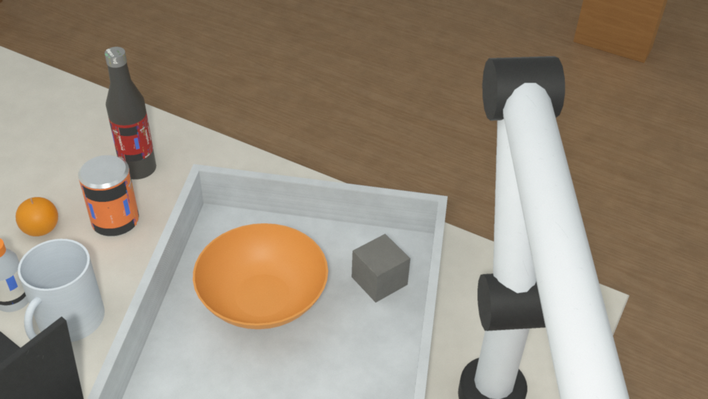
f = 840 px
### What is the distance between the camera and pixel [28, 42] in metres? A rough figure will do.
2.96 m

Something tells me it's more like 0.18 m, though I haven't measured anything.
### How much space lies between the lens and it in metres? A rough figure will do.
2.96 m

